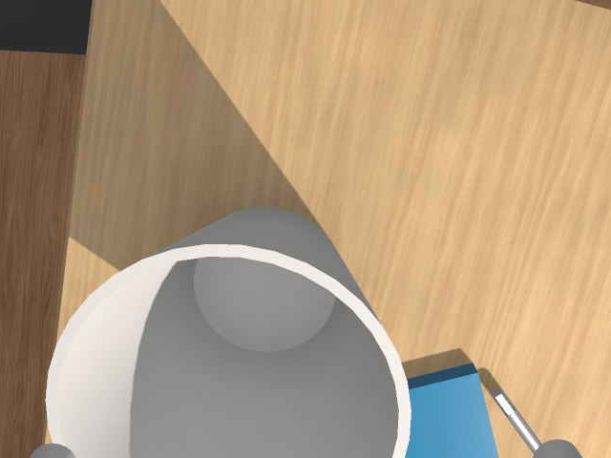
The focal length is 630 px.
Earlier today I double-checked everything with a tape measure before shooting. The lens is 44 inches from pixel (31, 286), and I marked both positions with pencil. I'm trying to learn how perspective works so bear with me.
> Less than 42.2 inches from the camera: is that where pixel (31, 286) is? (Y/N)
N.
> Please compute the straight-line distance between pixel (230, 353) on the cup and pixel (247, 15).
5.4 inches
